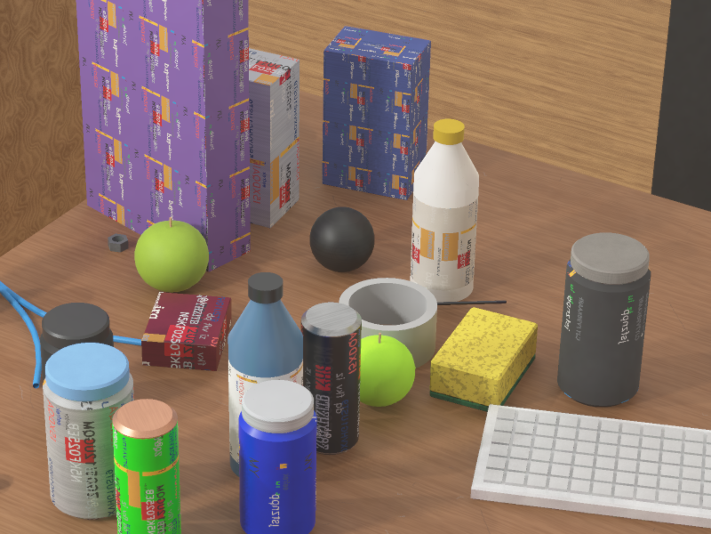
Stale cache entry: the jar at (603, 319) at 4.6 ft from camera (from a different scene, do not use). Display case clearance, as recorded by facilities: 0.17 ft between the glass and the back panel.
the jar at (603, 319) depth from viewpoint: 6.3 ft
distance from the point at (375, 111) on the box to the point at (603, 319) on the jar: 1.5 ft
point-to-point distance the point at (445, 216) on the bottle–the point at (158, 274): 1 ft
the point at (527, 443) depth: 6.2 ft
